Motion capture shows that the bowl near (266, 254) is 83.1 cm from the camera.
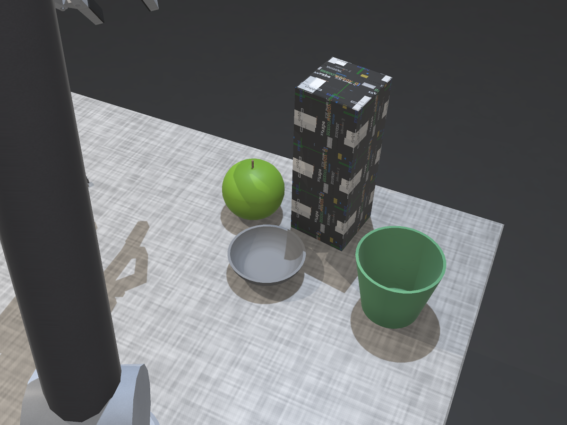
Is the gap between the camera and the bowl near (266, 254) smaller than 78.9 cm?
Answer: no
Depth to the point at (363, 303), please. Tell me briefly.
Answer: Depth: 75.3 cm.
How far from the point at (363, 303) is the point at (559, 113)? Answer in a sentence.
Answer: I get 205.6 cm.
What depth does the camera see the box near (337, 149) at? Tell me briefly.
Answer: 73.4 cm from the camera.
